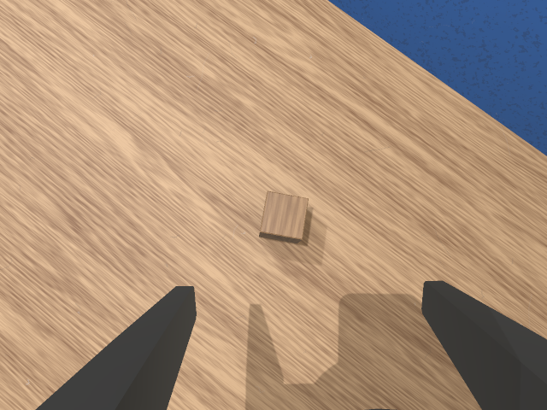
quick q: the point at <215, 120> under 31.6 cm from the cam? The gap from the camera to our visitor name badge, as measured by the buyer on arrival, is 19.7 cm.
yep
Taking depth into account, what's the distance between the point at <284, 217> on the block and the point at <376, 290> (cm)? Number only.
8.3
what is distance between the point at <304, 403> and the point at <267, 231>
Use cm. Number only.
11.1
